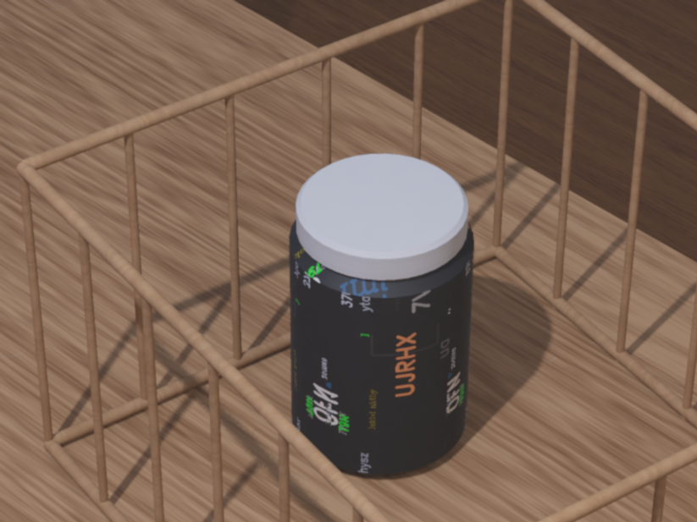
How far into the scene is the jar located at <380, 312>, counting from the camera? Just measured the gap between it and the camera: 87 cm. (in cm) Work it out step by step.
Distance ≈ 87.0 cm (your figure)
So the depth is 87.0 cm.
